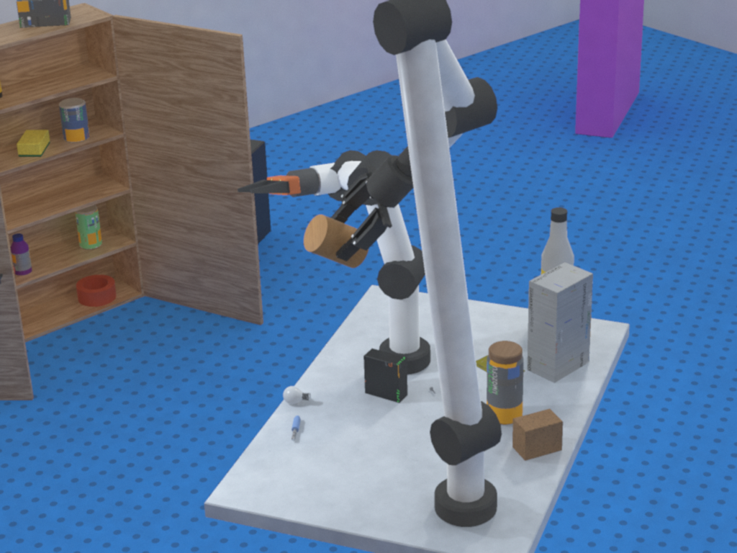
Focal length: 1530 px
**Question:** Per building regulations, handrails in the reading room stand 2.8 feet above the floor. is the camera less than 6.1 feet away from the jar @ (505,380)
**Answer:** Nope.

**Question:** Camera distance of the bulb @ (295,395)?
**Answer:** ~8.7 feet.

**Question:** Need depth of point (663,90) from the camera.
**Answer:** ~19.7 feet.

